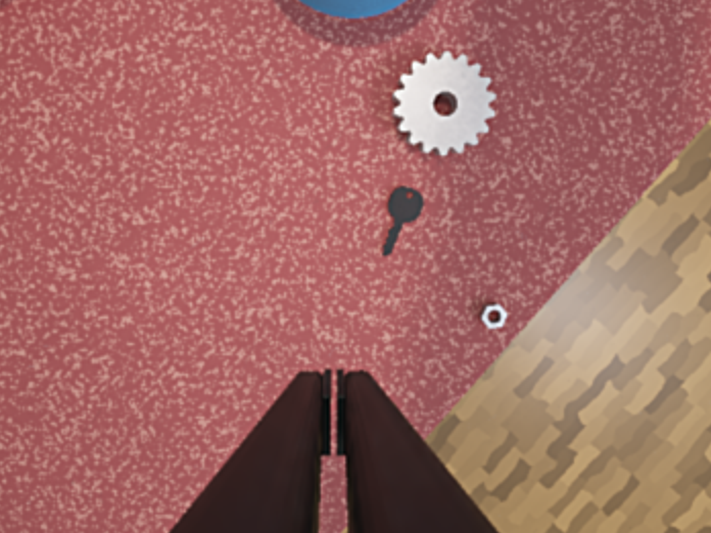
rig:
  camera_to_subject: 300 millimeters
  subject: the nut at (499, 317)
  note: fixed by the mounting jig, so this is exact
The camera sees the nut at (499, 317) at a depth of 300 millimeters.
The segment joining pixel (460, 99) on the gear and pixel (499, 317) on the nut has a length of 127 millimeters.
